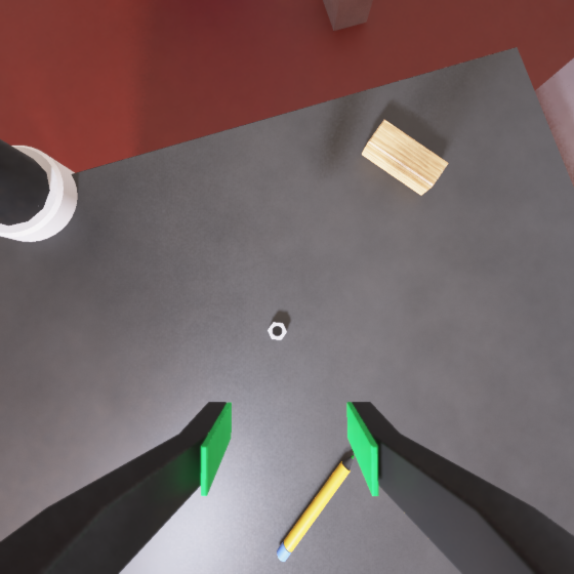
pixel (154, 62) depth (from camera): 1.055 metres
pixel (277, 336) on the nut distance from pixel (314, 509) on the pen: 0.161 metres
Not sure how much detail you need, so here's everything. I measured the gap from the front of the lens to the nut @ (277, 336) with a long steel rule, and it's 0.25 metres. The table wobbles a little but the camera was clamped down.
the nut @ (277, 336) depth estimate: 0.25 metres
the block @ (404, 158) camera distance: 0.252 metres
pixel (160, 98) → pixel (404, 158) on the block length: 1.203 metres
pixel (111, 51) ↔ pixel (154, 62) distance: 0.181 metres
